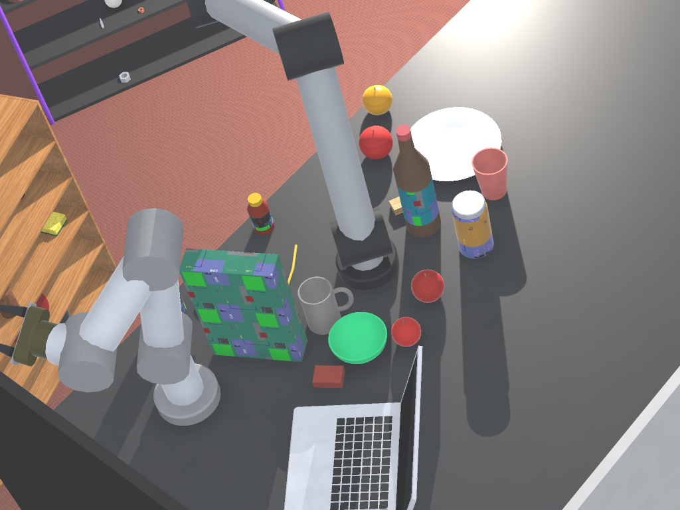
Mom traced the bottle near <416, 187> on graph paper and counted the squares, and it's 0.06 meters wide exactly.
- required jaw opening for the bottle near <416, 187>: 0.06 meters
